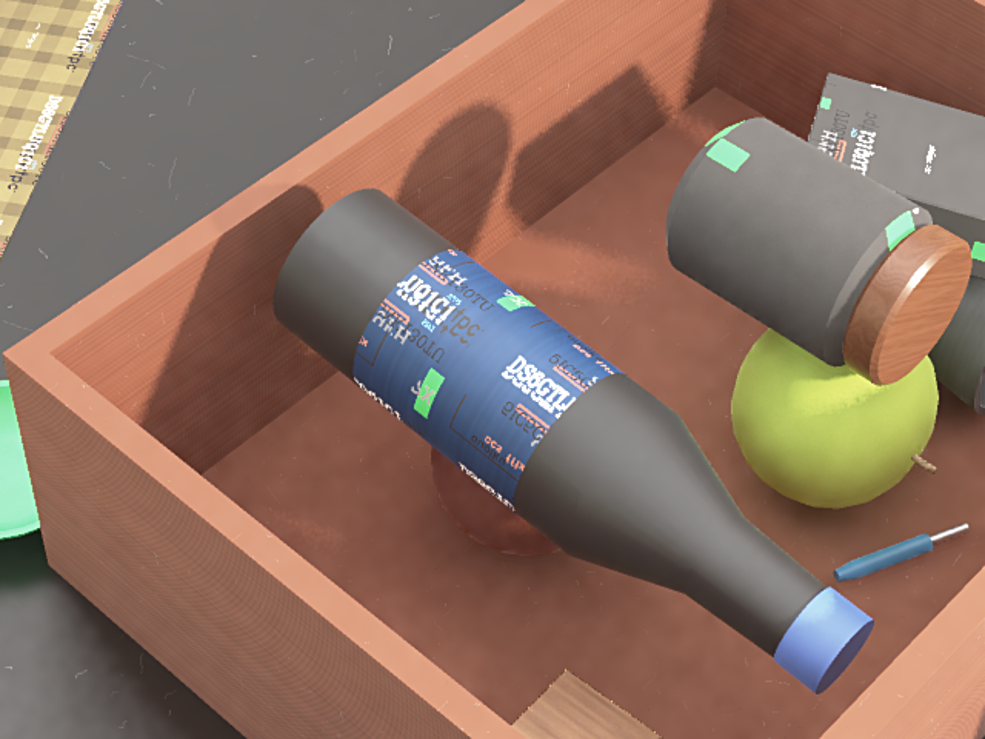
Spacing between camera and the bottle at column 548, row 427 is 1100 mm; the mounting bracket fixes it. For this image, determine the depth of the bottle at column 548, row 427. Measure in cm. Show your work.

Depth = 110.0 cm (your figure)
There's nothing to calculate: the depth is 110.0 cm.
